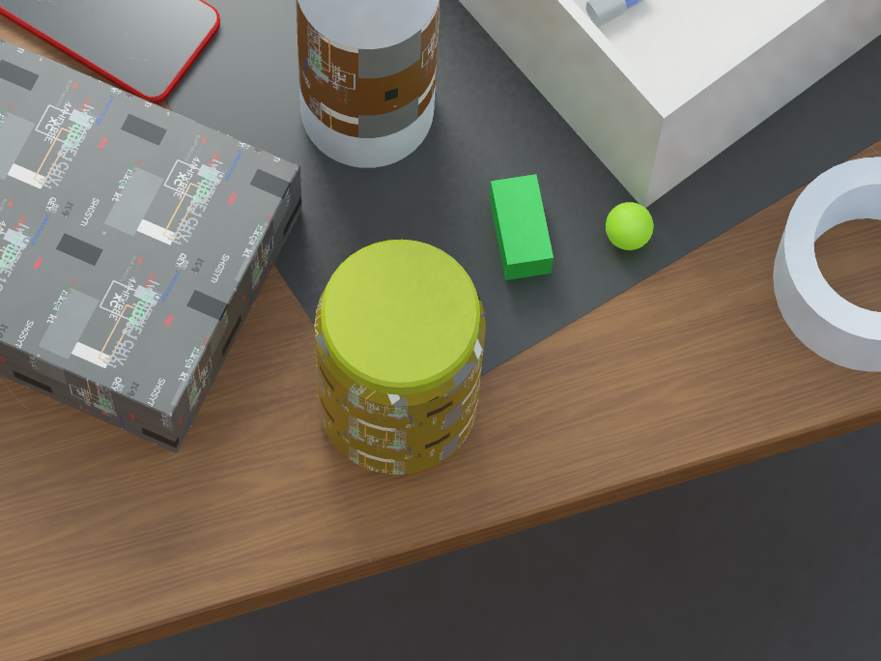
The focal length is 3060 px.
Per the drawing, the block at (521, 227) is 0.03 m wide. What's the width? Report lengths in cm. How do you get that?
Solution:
True size = 3.0 cm (from the question)
There's nothing to calculate: the width is 3.0 cm.
